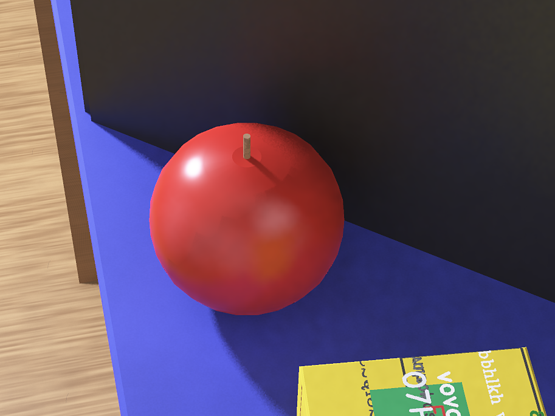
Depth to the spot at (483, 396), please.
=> About 14.2 inches
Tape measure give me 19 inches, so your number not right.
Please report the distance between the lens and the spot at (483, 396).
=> 19 inches
